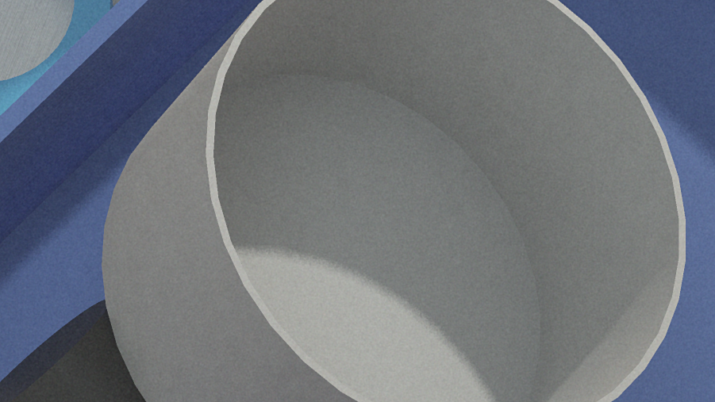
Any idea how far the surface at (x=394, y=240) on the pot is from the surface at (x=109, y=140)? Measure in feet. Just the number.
0.5

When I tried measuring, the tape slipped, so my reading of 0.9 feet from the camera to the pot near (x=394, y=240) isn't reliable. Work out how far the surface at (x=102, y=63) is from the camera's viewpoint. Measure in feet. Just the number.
4.9

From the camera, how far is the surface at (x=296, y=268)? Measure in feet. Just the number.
4.8

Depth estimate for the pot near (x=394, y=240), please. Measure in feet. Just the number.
4.8

